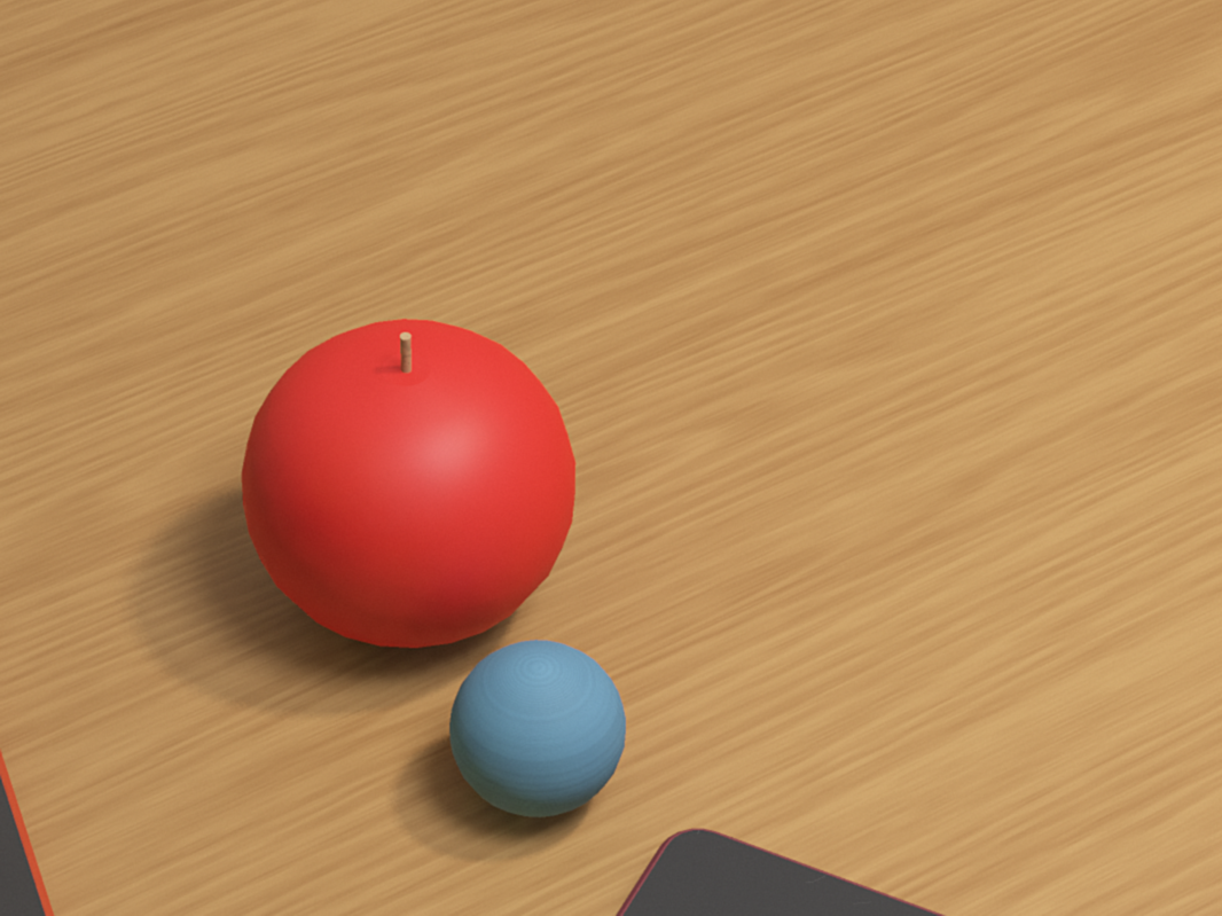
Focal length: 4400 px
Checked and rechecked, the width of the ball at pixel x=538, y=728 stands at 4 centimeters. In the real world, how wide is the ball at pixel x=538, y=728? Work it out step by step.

Real size: about 4.0 cm, as given
So the width is 4.0 cm.
